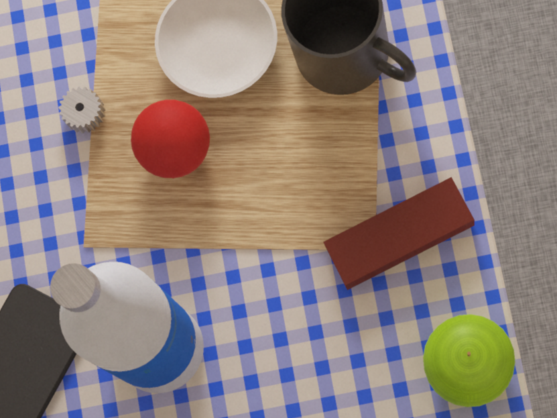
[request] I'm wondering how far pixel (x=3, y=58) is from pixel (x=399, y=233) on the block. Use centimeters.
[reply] Somewhere around 39.2 cm.
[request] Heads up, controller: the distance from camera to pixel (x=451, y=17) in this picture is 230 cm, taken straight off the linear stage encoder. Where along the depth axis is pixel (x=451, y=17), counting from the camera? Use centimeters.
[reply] Depth: 230 cm.
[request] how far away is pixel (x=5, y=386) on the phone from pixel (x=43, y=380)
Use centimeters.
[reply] Straight line: 3.3 cm.
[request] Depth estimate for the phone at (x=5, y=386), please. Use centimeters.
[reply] The camera is 134.3 cm from the phone at (x=5, y=386).
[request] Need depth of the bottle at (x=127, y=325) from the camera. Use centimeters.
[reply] It's 112.8 cm away.
